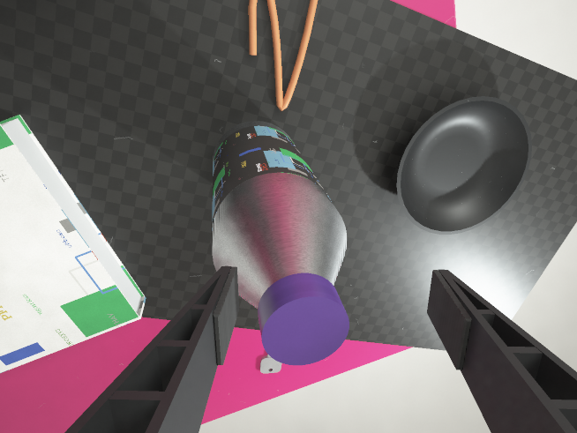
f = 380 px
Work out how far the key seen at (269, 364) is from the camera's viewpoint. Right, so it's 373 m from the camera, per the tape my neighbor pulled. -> That 373 m doesn't fit this picture. I'd estimate 373 mm.
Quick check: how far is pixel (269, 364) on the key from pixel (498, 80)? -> about 315 mm
